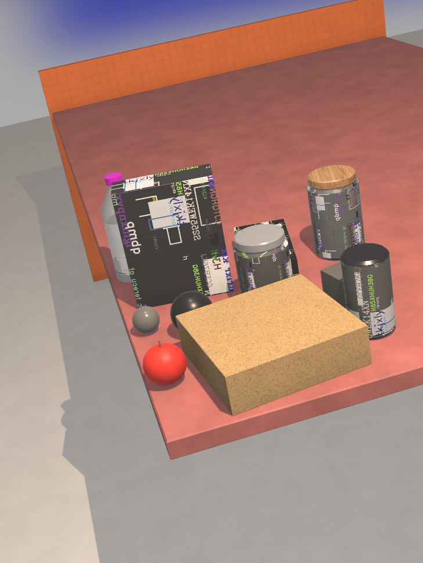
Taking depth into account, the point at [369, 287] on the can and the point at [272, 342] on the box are 15.6 centimeters apart.
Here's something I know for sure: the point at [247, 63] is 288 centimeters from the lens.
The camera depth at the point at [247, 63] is 288 centimeters.
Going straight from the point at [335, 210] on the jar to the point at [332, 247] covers 6.8 centimeters.
